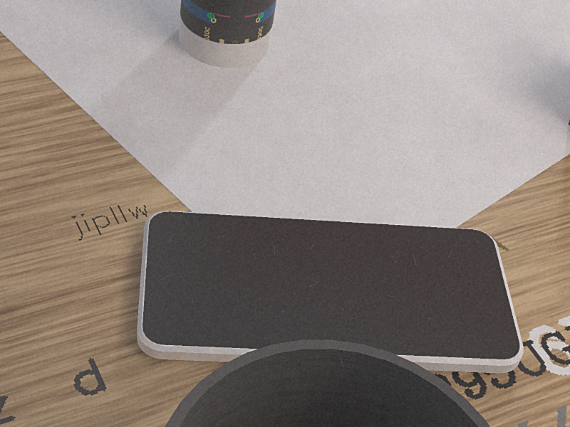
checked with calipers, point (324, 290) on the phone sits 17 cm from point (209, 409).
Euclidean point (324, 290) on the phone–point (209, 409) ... 17 cm
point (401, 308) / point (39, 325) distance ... 15.1 cm
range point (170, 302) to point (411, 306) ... 10.3 cm
